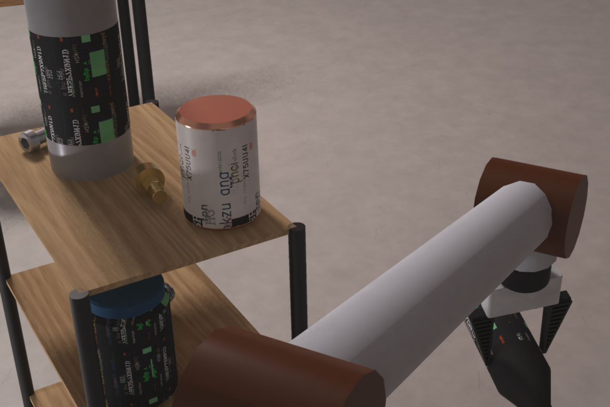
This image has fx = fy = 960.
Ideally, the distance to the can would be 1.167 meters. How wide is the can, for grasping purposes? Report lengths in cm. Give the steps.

Depth ~ 88.2 cm
Edge pixels: (179, 165), (258, 159)
Span in the image = sqrt((258 - 179)**2 + (165 - 159)**2) = 79 px
Physical span = depth * span in the image / focal length = 88.2 * 79 / 960 = 7.3 cm
